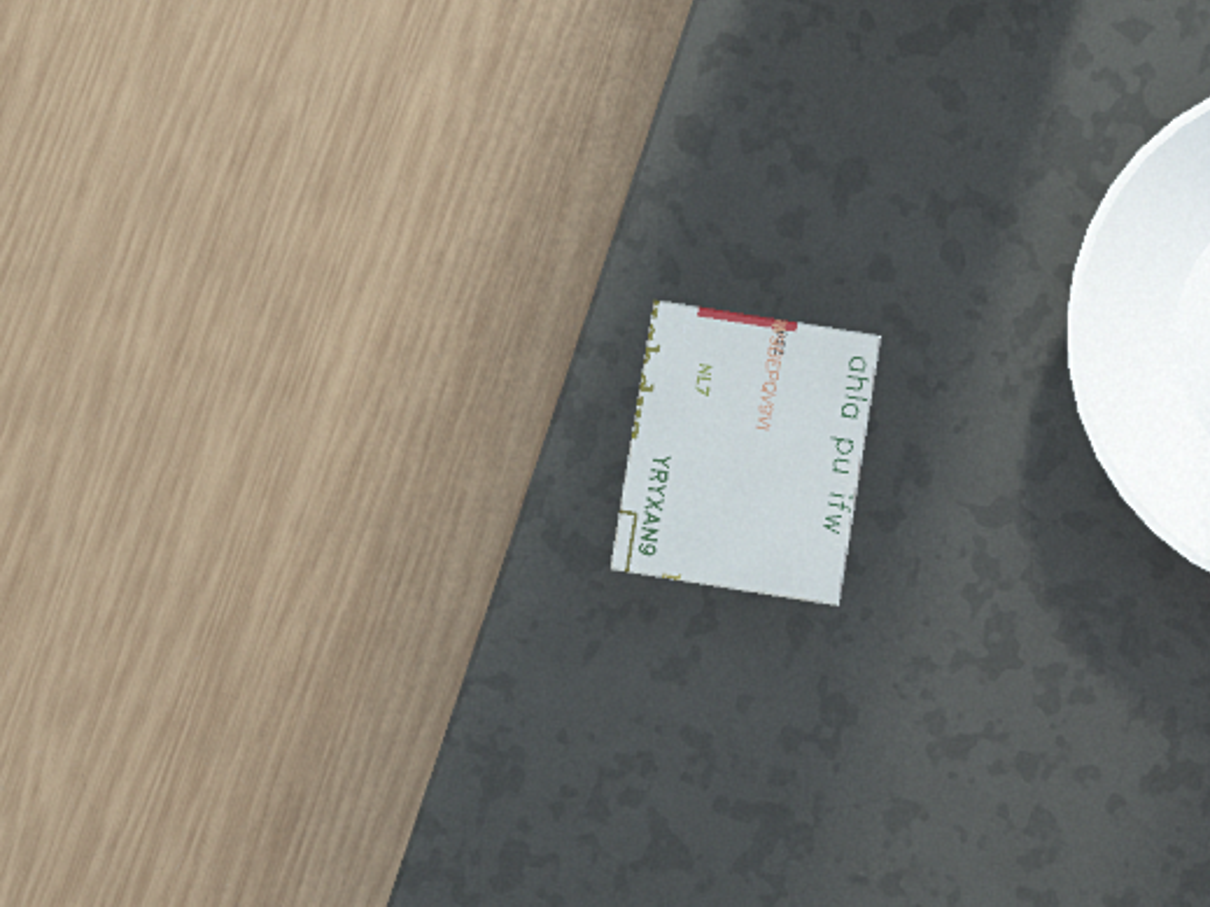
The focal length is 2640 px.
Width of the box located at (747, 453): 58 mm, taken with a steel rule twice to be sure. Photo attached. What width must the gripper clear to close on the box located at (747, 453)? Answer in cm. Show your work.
Actual size: about 5.8 cm (given)
No estimate is needed, so the answer is 5.8 cm.
